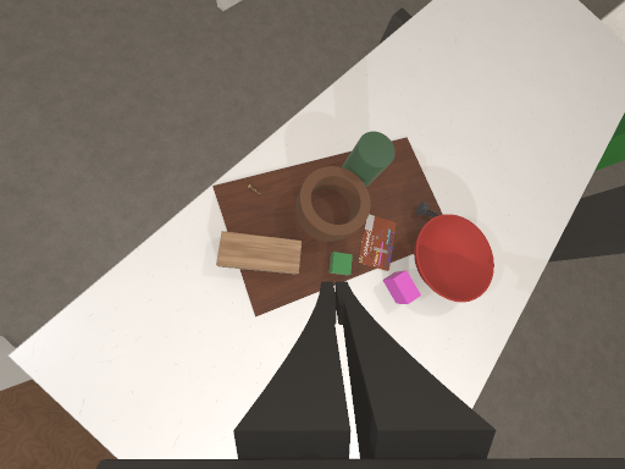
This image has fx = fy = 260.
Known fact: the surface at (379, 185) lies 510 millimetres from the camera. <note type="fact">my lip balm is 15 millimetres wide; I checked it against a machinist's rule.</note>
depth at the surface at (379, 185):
510 millimetres
